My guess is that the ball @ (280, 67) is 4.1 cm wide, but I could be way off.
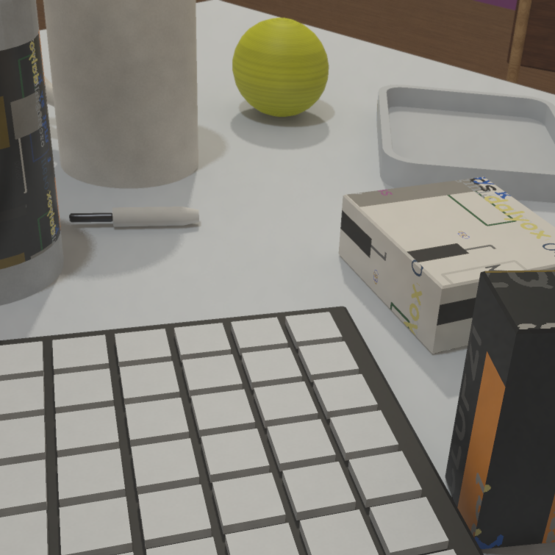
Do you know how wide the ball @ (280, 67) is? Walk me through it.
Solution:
Distance ≈ 49.9 cm
Edges: (245, 32), (315, 101)
Span in pixels = √((315 - 245)² + (101 - 32)²) = 98 px
Focal length ≈ 860 px
Real span = distance × span in pixels / focal length = 49.9 × 98 / 860 = 5.7 cm
